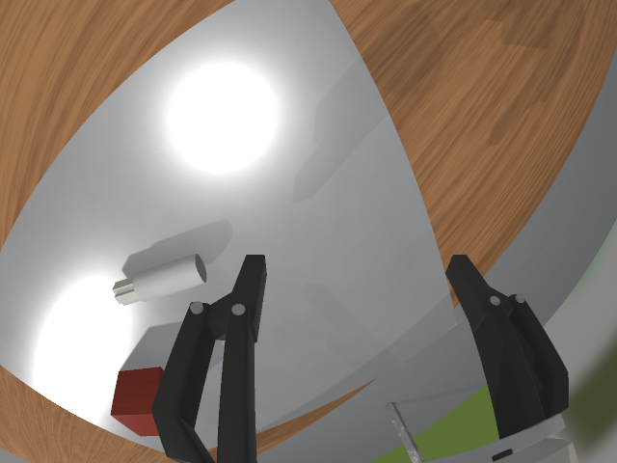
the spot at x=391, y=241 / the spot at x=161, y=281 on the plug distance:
12.7 cm
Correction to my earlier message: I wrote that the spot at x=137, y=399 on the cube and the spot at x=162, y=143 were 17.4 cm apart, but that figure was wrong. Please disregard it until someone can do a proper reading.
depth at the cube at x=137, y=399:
13.9 cm
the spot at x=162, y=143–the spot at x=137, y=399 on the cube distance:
16.4 cm
